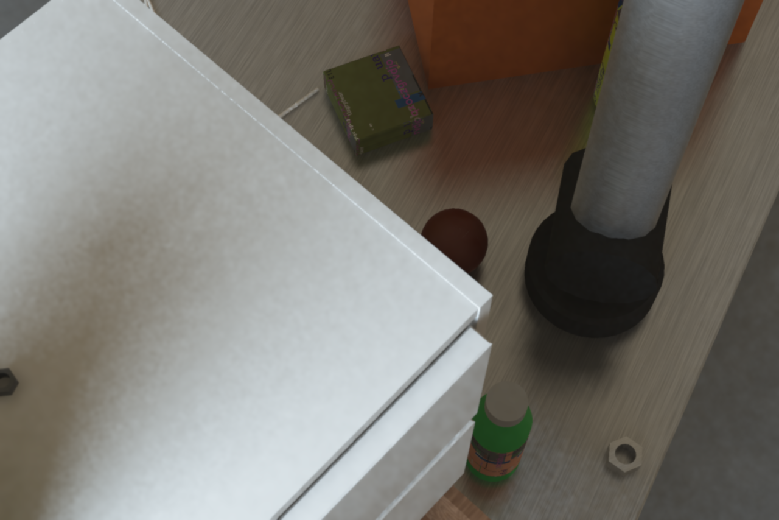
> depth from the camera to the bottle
~92.6 cm
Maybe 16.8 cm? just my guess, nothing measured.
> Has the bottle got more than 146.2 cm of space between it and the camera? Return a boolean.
False
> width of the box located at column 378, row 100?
~7.7 cm
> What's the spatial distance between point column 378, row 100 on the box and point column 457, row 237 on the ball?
~16.5 cm
